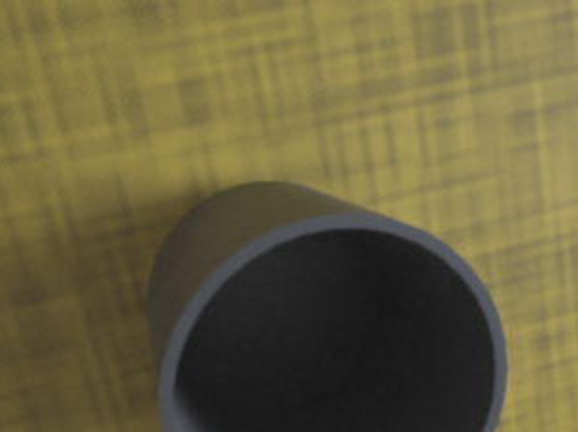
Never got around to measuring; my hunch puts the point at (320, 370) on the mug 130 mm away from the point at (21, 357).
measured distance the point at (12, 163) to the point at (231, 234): 90 mm
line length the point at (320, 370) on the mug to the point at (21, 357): 98 mm
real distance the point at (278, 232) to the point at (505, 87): 134 mm
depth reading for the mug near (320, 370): 243 mm
